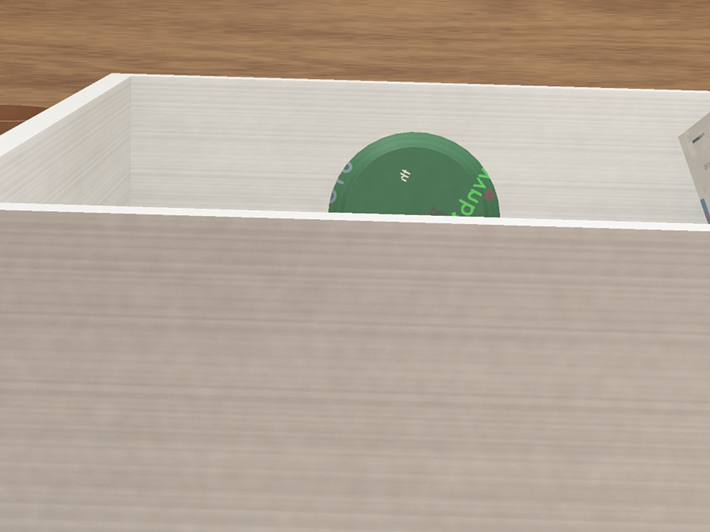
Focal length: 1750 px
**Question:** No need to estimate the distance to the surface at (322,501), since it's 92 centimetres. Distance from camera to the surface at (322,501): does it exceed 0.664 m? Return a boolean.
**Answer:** True

